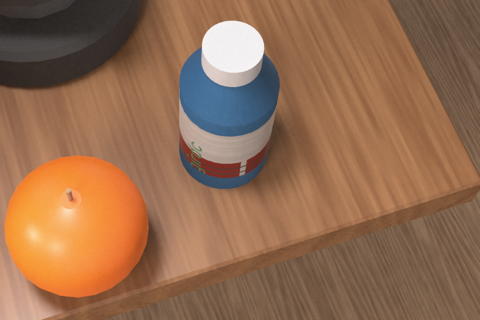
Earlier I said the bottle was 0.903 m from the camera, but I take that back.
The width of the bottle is 0.05 m.
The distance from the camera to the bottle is 0.443 m.
